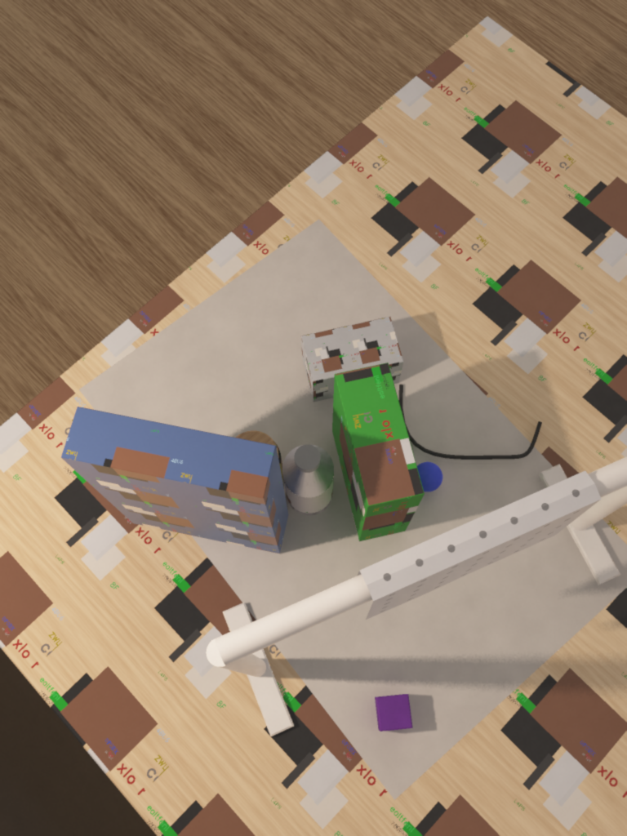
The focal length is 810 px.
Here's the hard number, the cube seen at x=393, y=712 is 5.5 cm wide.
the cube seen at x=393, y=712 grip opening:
5.5 cm
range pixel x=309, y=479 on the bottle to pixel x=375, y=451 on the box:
13.9 cm
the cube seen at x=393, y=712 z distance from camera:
132.3 cm
